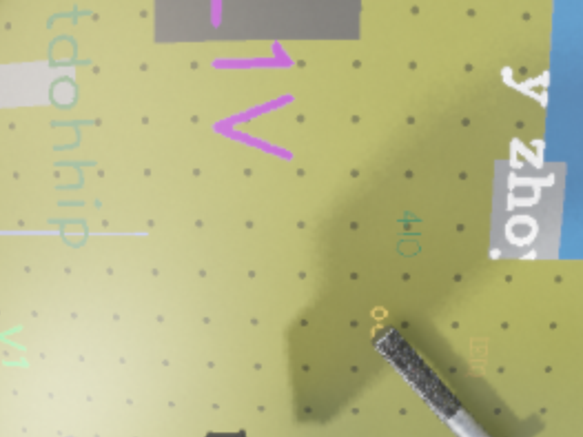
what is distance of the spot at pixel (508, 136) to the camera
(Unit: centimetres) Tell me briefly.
Depth: 10.5 centimetres.
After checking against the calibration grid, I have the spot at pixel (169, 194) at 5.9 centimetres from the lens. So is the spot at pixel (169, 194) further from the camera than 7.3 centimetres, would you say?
no
